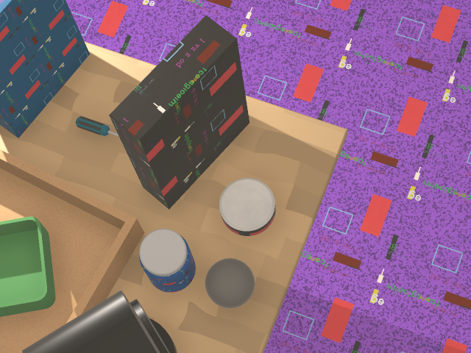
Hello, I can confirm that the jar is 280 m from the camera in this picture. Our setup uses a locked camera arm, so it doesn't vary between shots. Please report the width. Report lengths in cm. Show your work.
280 m can't be right, so I'll go by the picture.
Distance: about 150.3 cm
Opposite edges: (145, 271), (189, 249)
Apparent size = sqrt((189 - 145)^2 + (271 - 249)^2) = 49 px
Focal length: about 1060 px
True size = distance * apparent size / focal length = 150.3 * 49 / 1060 = 6.9 cm
